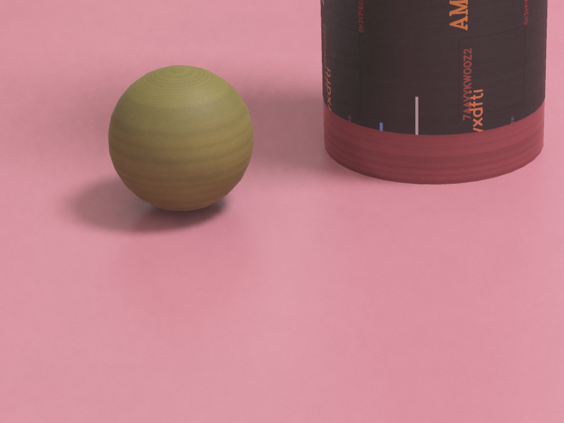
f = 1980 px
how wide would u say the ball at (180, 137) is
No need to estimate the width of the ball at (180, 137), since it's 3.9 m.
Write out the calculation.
3.9 m can't be right, so I'll go by the picture.
Distance from the camera ≈ 53.2 cm
Endpoints: (108, 138), (253, 138)
Apparent span = 253 − 108 = 145 px
Actual span = distance from the camera × apparent span ÷ focal length = 53.2 × 145 ÷ 1980 = 3.9 cm
